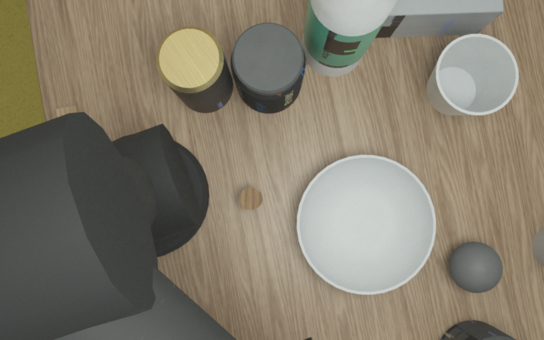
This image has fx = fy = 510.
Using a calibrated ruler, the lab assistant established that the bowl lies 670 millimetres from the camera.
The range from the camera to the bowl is 670 millimetres.
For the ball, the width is 63 millimetres.
